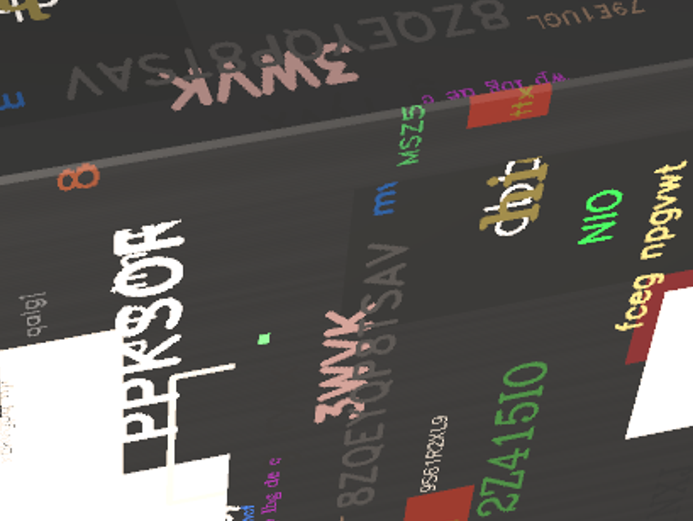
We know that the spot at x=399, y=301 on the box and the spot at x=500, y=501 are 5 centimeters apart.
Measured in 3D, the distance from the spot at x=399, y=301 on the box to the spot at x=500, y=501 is 5 centimeters.
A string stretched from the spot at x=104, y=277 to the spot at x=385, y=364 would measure 4 centimeters.
